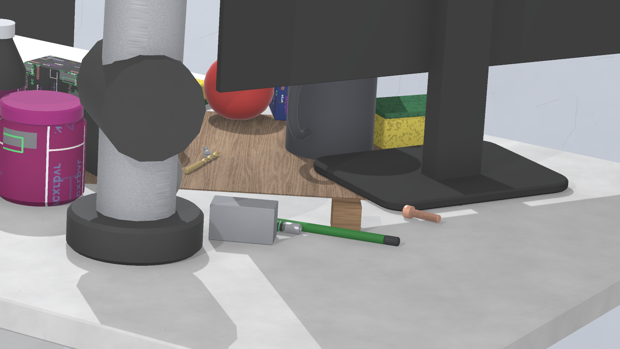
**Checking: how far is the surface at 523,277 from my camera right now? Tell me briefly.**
Approximately 8.3 ft.

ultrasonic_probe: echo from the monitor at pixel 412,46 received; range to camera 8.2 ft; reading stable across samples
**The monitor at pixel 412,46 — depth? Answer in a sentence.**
It's 8.2 ft, as stated.

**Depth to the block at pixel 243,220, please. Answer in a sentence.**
That's 7.7 ft.

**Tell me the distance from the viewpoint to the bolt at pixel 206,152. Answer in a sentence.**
It's 8.5 ft away.

